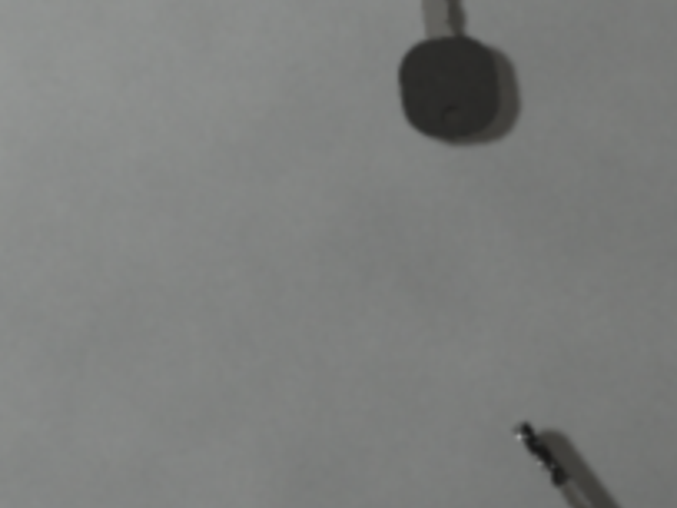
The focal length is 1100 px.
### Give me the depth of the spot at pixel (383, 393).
236 mm.

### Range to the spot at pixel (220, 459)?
243 mm.

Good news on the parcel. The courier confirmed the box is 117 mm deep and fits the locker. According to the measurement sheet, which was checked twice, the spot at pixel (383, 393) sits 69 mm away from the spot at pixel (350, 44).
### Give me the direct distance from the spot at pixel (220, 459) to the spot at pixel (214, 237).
45 mm.

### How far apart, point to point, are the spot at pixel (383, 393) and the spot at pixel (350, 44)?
69 mm.

